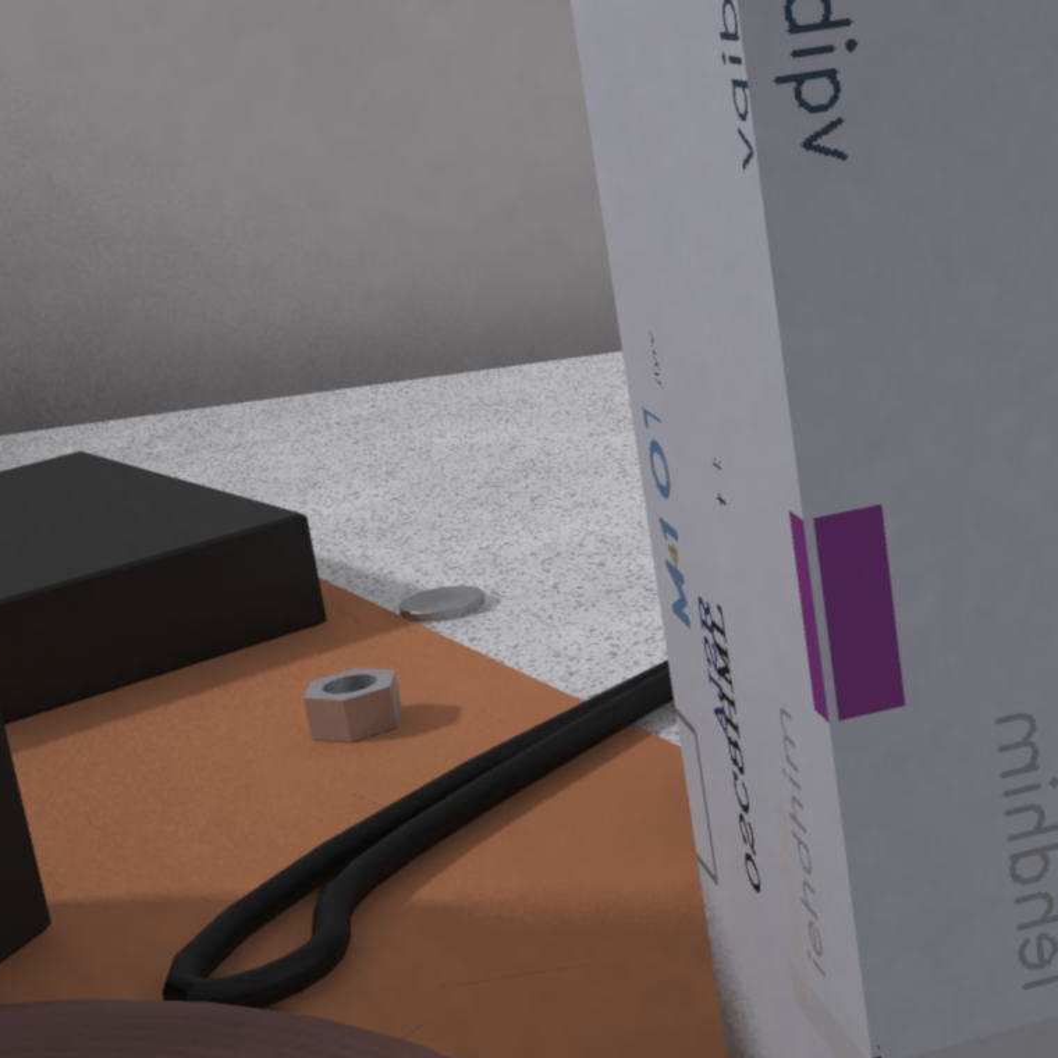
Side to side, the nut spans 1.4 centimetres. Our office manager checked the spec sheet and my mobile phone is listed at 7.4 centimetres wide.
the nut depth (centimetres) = 35.4
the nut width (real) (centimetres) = 1.4
